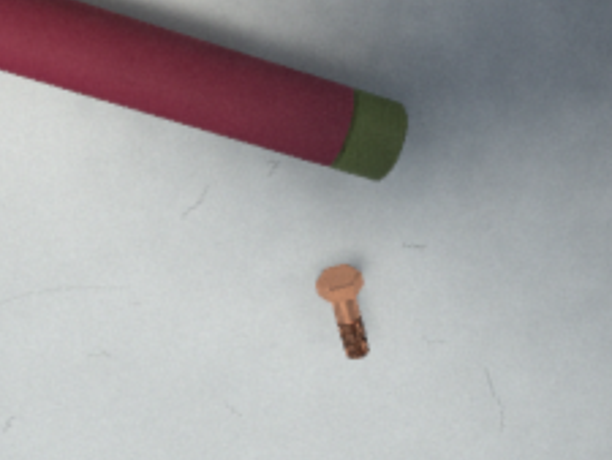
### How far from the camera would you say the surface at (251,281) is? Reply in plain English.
22 cm from the camera.

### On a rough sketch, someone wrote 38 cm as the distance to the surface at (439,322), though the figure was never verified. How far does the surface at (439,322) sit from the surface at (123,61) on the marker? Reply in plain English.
Estimated: 10.1 cm.

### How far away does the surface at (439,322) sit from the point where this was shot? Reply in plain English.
The surface at (439,322) sits about 23 cm away.

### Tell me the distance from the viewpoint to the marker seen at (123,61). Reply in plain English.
It's 17.4 cm away.

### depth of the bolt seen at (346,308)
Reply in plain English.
That's 21.7 cm.

